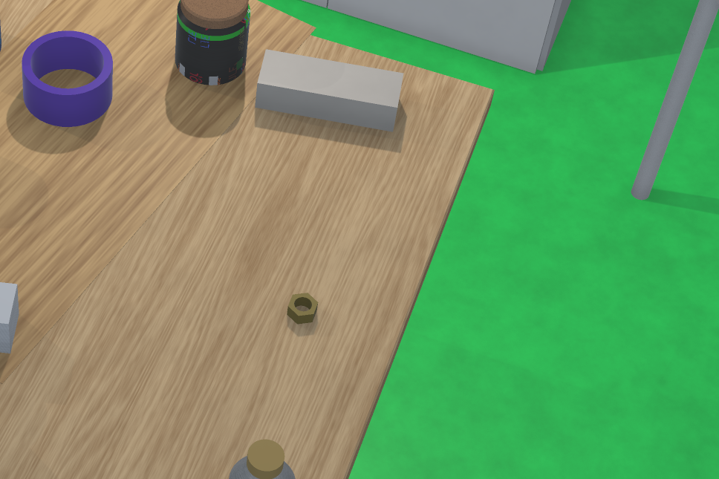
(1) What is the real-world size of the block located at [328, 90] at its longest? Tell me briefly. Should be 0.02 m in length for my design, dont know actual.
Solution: Approximately 0.15 m.
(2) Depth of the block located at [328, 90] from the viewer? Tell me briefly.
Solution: 1.8 m from the camera.
